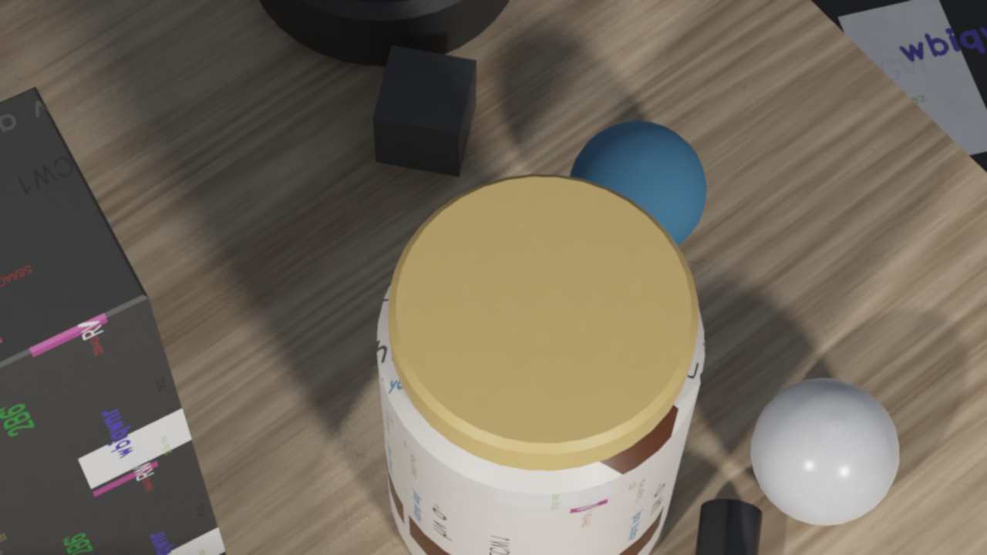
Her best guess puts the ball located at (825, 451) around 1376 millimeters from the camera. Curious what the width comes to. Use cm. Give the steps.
Depth ≈ 60.3 cm
Edge pixels: (758, 418), (890, 484)
Size in pixels = √((890 - 758)² + (484 - 418)²) = 148 px
Focal length ≈ 2100 px
Actual size = depth × size in pixels / focal length = 60.3 × 148 / 2100 = 4.2 cm
